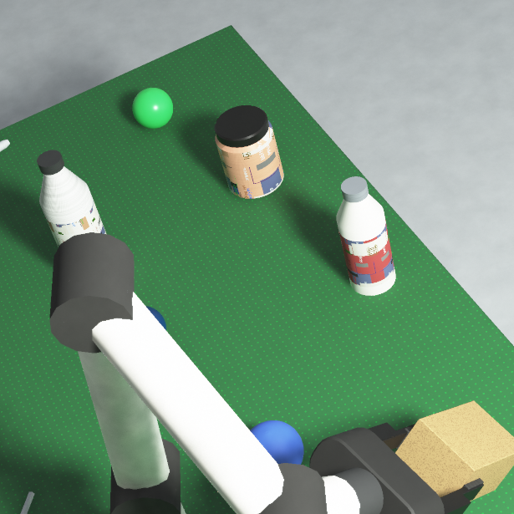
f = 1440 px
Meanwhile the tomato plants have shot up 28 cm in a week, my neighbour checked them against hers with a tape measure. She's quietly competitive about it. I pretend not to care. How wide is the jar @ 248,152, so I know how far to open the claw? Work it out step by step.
Depth ≈ 184.7 cm
Opposite edges: (220, 159), (275, 145)
Size in the image = √((275 - 220)² + (159 - 145)²) = 57 px
Physical size = depth × size in the image / focal length = 184.7 × 57 / 1440 = 7.3 cm
